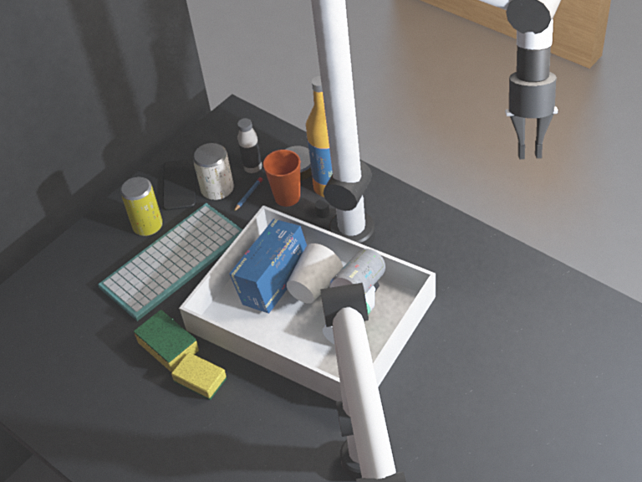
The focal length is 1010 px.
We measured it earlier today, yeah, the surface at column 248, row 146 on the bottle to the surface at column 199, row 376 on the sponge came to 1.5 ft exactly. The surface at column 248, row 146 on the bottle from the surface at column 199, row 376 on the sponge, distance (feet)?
1.5 ft
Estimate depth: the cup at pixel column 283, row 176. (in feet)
around 5.6 ft
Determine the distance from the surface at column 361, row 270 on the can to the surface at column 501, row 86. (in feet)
around 4.7 ft
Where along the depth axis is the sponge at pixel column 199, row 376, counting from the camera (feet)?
around 5 ft
